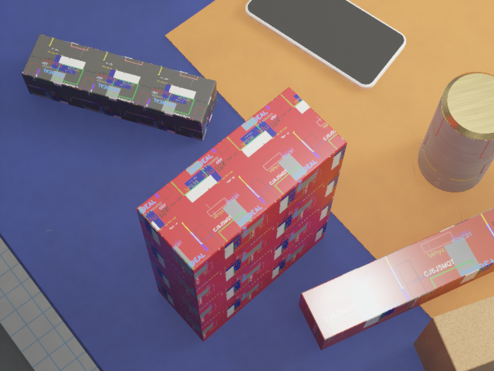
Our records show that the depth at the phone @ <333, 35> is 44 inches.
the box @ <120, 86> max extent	8.6 inches
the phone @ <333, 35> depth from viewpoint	44 inches
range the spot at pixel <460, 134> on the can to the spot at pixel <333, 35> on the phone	10.1 inches
